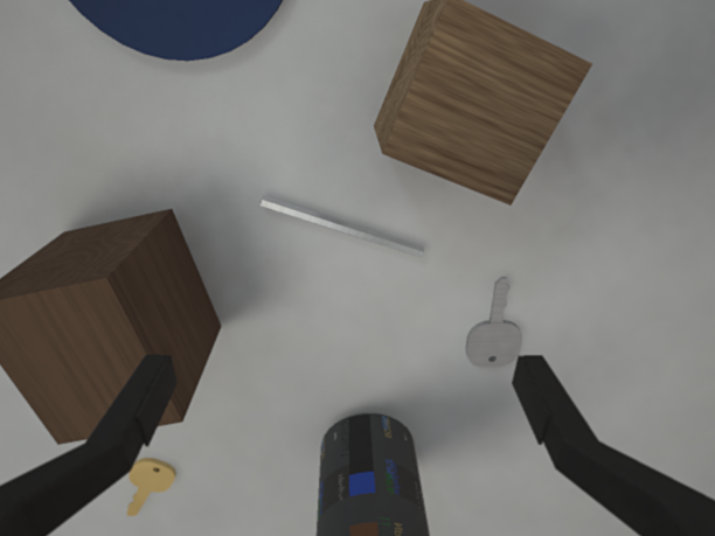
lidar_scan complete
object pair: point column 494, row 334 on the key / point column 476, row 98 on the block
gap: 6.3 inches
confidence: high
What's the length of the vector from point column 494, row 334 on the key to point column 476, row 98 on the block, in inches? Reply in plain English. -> It's 6.3 inches, as stated.
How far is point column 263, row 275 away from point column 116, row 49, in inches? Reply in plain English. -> 5.1 inches
